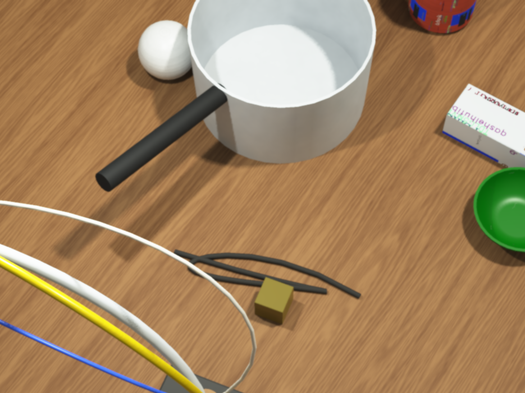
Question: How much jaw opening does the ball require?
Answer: about 6 cm

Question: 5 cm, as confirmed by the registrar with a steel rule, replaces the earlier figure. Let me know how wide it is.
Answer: 5 cm

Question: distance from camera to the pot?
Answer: about 111 cm

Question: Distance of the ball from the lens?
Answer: about 106 cm

